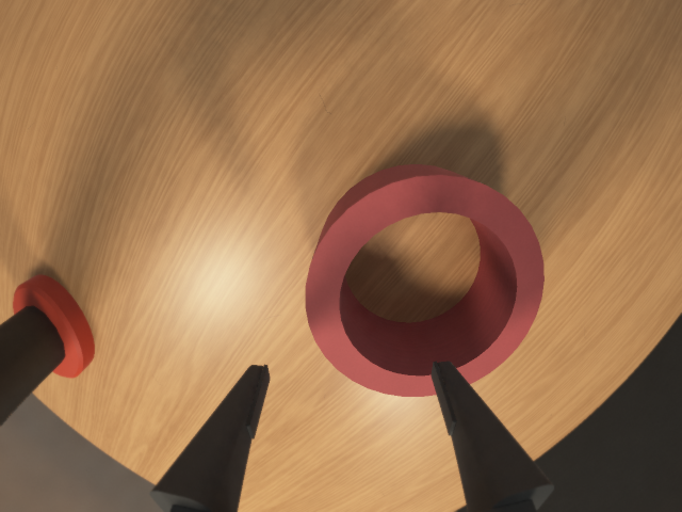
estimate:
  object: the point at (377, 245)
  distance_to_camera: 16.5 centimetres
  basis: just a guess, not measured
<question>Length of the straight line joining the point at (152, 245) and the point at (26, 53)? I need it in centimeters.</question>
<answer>18.9</answer>
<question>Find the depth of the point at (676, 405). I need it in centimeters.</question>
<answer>28</answer>
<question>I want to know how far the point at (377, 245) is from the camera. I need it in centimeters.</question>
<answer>17.5</answer>
